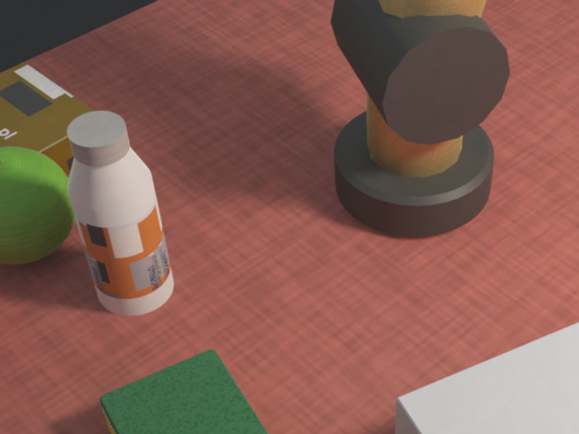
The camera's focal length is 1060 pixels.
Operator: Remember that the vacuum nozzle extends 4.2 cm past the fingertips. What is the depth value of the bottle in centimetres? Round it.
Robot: approximately 57 cm
